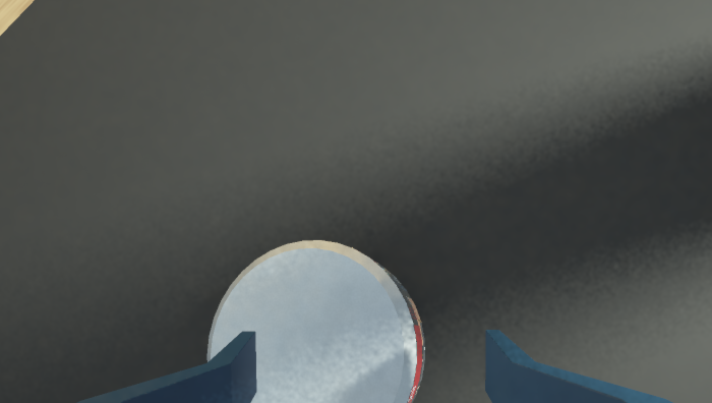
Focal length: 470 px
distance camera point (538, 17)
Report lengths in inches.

8.8 in

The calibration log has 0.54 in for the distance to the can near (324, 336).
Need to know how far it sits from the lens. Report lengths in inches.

I think there's been a mix-up: it looks like 6.9 in, not 0.54 in.

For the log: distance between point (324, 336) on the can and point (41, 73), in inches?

10.4 in

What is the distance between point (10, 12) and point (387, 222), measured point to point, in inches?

20.1 in

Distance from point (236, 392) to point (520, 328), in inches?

4.7 in

